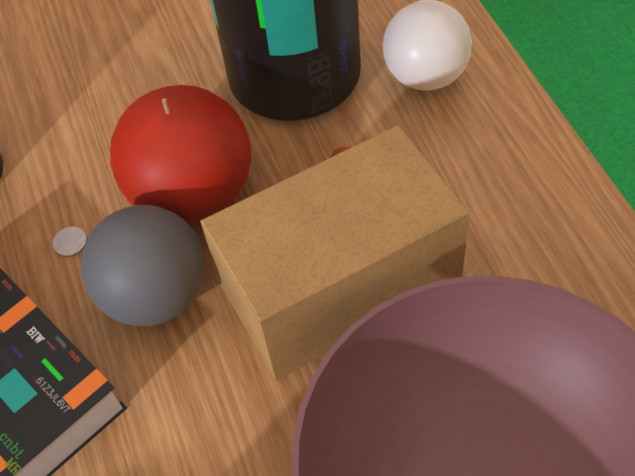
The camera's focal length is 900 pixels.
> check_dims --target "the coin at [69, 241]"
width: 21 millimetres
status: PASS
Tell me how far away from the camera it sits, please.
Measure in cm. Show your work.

True size = 2.1 cm, as given
Edges: (54, 249), (85, 234)
Size in pixels = √((85 − 54)² + (249 − 234)²) = 34 px
Depth = focal length × true size / size in pixels = 900 × 2.1 / 34 = 55.6 cm
